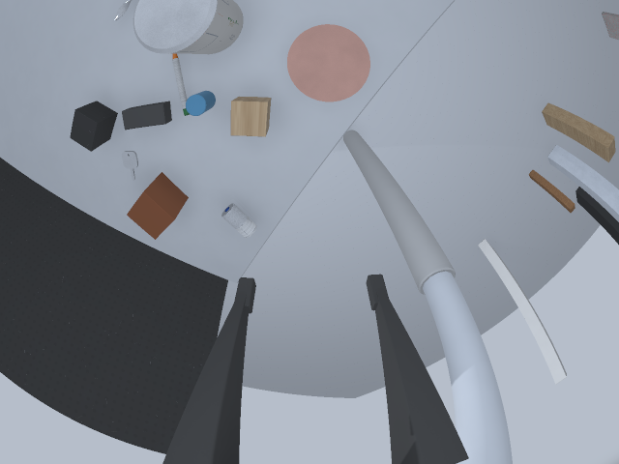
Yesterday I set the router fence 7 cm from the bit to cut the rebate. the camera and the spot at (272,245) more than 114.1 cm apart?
Yes
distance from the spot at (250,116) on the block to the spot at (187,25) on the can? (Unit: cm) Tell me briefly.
Around 12.3 cm, point to point.
